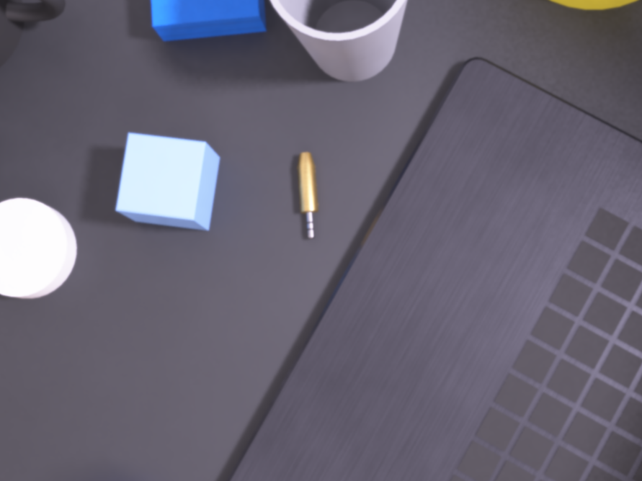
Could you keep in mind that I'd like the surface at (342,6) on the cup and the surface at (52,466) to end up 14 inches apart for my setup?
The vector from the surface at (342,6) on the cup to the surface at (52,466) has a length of 11 inches.
